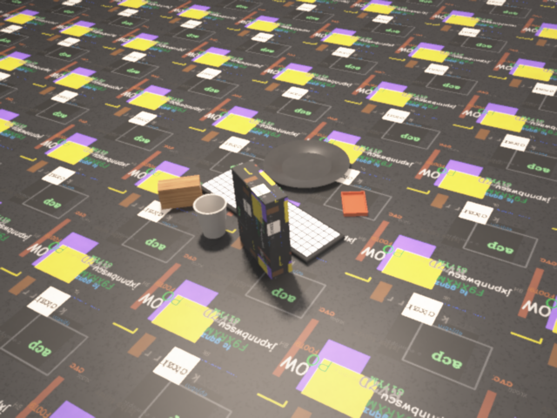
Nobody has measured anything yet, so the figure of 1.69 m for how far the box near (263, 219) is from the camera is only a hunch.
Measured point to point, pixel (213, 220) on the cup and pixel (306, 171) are 0.37 m apart.
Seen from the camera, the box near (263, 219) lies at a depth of 1.31 m.
